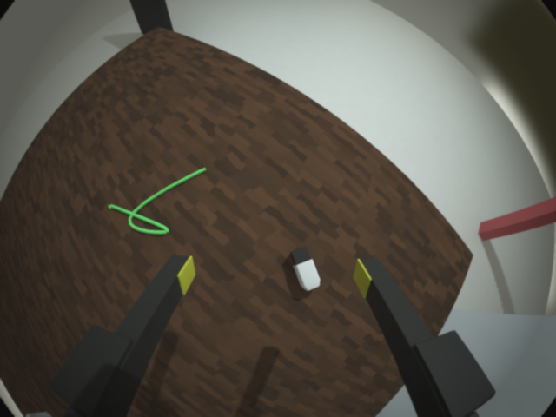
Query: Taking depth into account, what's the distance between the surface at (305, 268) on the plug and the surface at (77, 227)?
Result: 31.5 cm.
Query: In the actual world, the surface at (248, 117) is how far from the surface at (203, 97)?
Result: 8.2 cm.
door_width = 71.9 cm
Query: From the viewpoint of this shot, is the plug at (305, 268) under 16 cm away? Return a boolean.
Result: False
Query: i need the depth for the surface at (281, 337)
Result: 19.5 cm.
